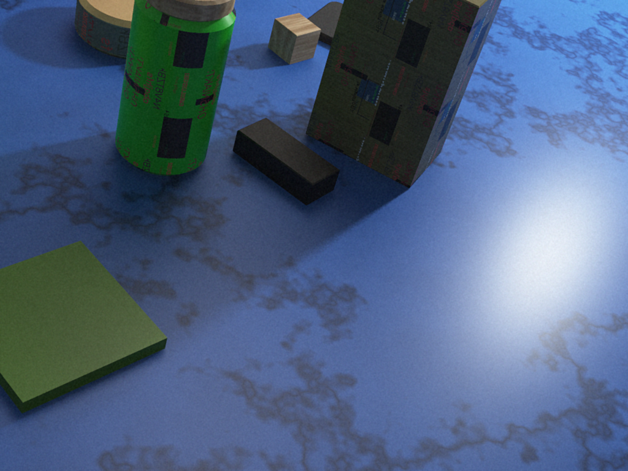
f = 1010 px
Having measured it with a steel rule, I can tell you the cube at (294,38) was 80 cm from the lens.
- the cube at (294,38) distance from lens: 80 cm.
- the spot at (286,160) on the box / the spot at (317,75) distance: 15.3 cm.
